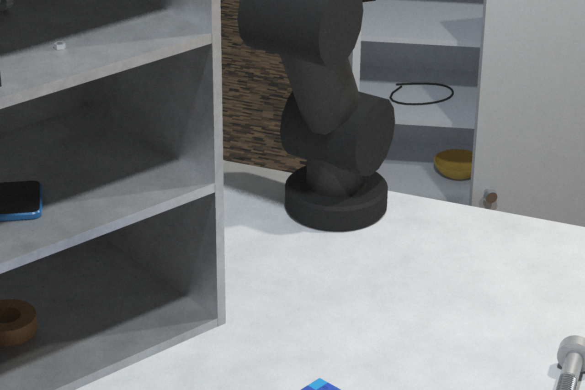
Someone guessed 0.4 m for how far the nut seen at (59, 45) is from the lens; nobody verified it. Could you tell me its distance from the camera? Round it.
1.5 m

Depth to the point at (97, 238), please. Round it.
1.9 m

